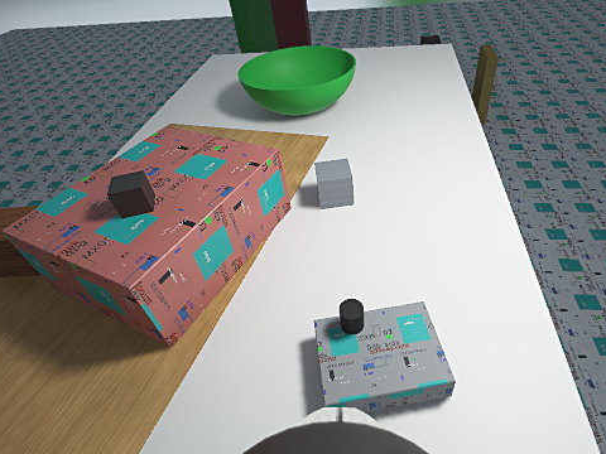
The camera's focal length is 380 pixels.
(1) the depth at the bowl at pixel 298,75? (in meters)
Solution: Depth: 0.688 meters.
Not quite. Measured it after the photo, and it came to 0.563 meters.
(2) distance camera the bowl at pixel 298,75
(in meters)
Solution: Based on your figure, 0.563 meters.
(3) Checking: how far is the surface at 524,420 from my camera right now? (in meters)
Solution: It's 0.199 meters away.
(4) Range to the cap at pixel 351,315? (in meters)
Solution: Depth: 0.223 meters.
